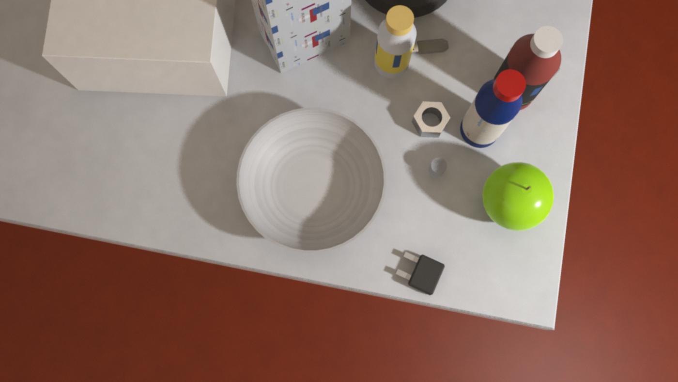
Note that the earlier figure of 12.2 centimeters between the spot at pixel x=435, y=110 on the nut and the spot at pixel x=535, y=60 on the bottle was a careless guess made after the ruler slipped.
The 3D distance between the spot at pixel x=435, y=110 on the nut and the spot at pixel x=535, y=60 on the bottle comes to 13.9 centimeters.
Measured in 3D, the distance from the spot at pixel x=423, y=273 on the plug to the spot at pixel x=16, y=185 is 49.6 centimeters.
